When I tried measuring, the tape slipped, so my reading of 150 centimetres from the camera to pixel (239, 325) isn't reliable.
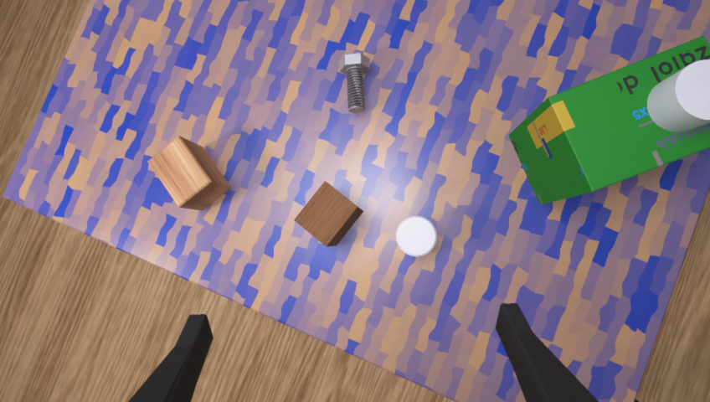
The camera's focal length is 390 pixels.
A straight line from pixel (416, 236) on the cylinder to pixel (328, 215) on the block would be 7.5 centimetres long.
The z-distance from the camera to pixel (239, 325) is 111.2 centimetres.
